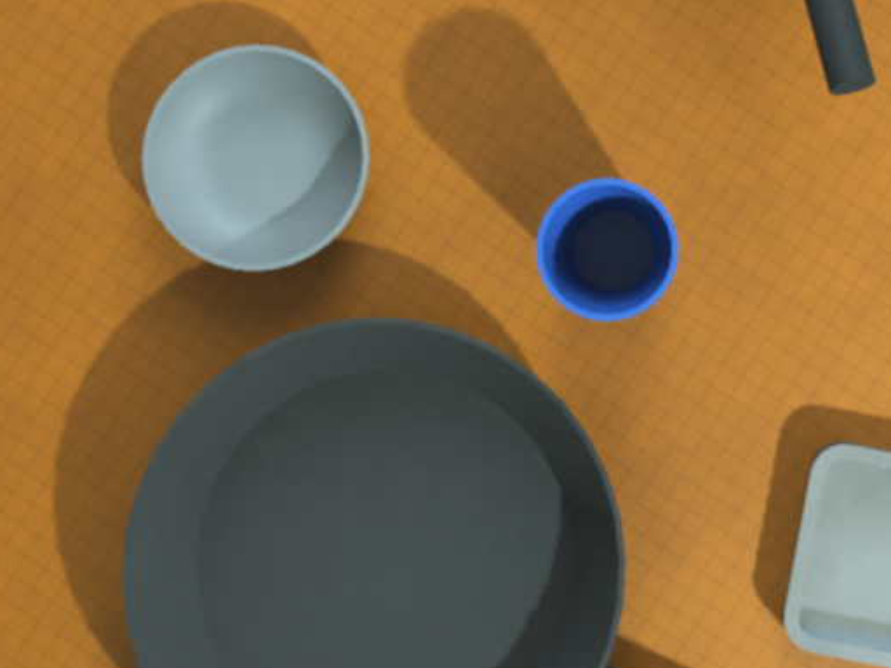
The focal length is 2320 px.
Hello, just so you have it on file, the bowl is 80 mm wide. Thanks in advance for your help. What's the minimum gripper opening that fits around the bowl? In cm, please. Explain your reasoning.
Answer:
Real span = 8.0 cm (your figure)
So the width is 8.0 cm.
